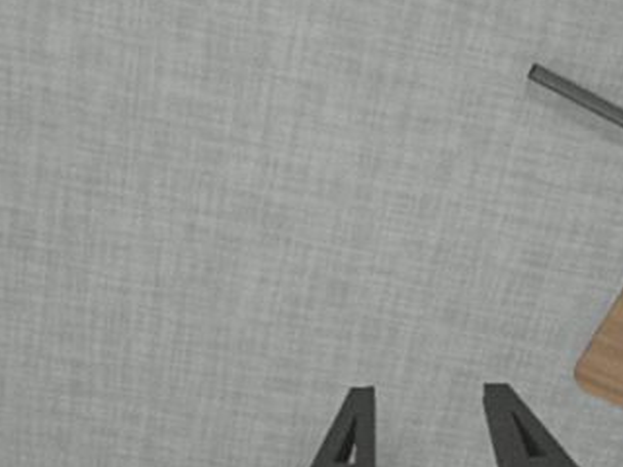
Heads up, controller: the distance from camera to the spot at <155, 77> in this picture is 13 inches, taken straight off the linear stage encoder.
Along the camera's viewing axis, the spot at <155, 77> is 13 inches out.
